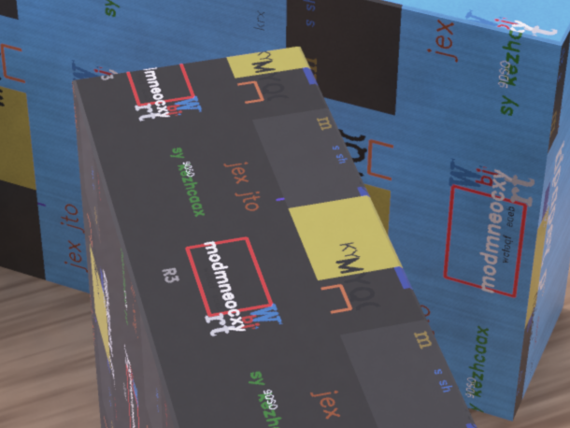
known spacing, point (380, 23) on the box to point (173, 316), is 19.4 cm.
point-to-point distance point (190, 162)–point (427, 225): 18.7 cm
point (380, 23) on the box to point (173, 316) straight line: 19.4 cm
